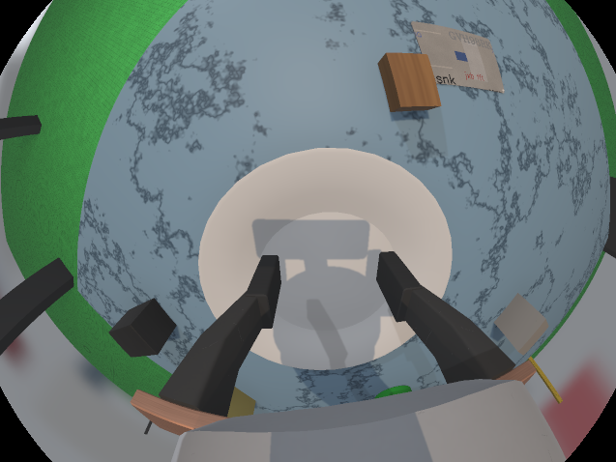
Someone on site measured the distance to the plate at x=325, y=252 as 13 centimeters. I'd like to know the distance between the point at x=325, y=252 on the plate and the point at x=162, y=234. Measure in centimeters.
Around 11.6 centimeters.
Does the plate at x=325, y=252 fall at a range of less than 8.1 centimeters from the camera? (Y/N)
N.
